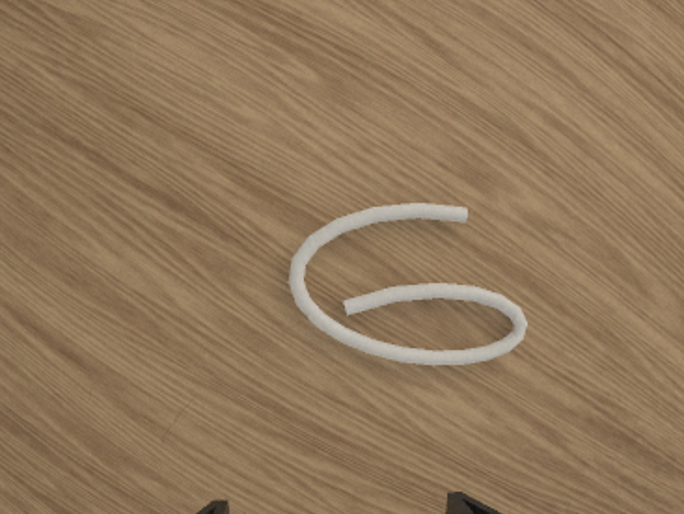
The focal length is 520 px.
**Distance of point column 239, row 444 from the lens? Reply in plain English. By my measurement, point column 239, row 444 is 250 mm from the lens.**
It's 250 mm away.

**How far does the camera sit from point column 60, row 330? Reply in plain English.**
Depth: 241 mm.

